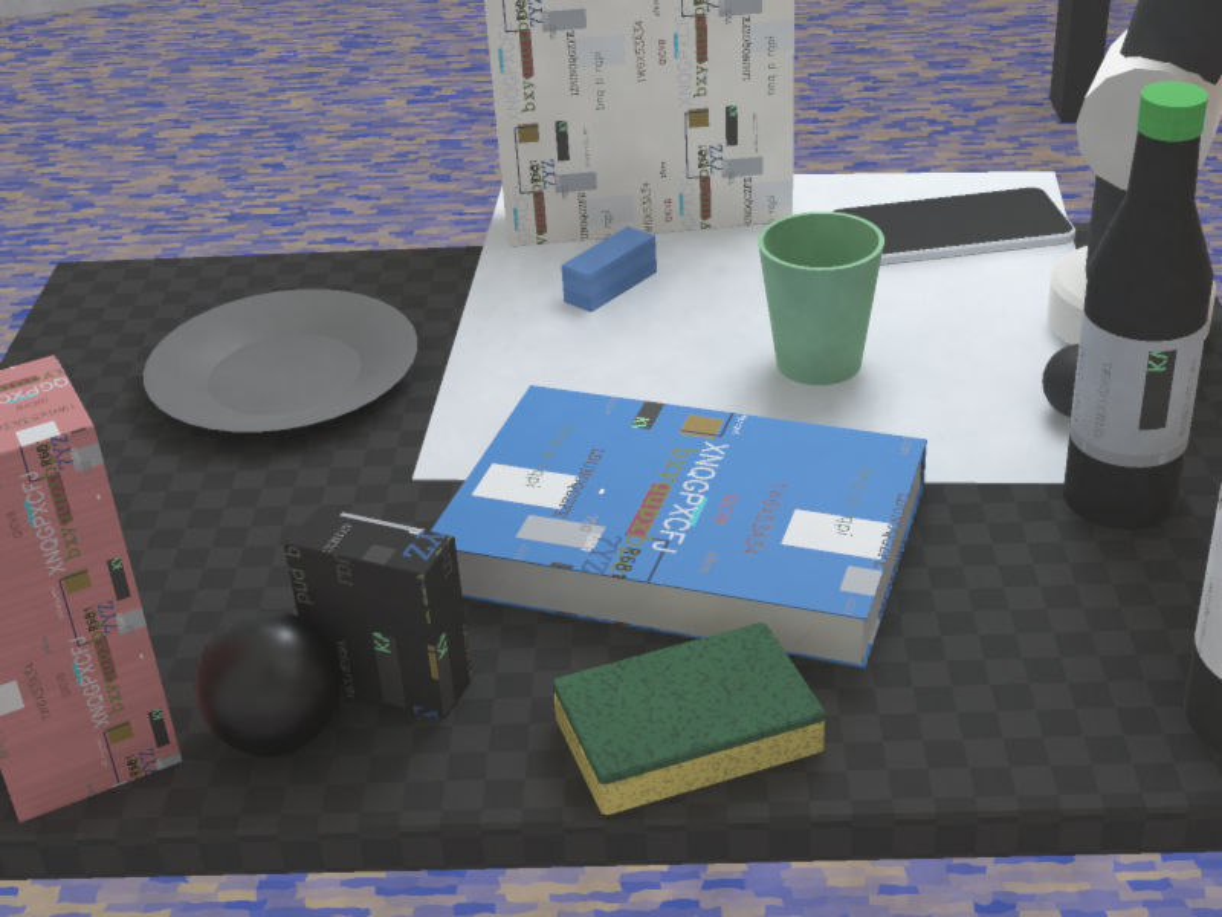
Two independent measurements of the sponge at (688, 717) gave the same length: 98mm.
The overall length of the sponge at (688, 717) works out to 98mm.
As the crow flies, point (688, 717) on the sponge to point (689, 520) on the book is 124mm.
